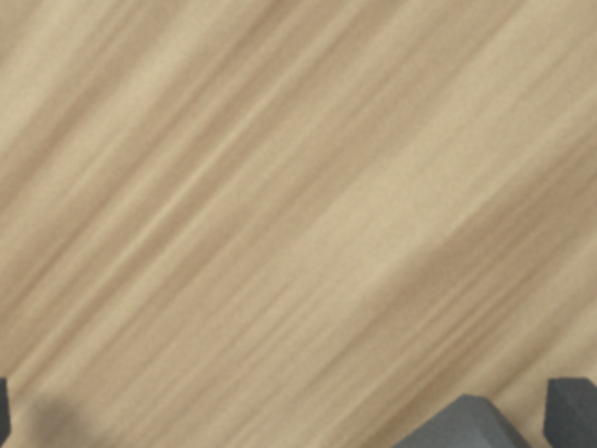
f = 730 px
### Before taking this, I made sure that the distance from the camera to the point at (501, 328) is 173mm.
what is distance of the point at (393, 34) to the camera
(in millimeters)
Depth: 156mm.

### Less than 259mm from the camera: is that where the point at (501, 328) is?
yep

